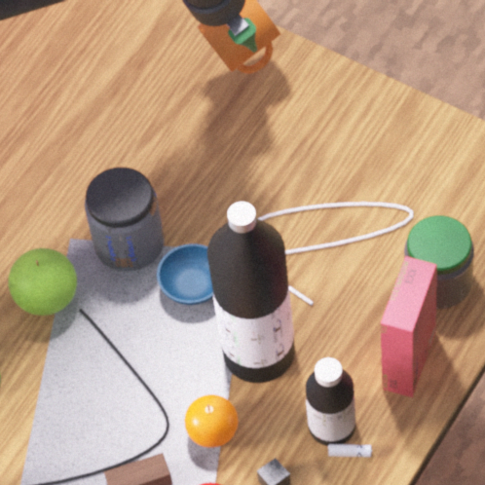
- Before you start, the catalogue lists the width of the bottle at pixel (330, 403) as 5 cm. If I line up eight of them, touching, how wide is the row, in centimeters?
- 40 cm.
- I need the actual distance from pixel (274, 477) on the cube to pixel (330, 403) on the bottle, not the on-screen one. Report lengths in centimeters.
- 11 cm.
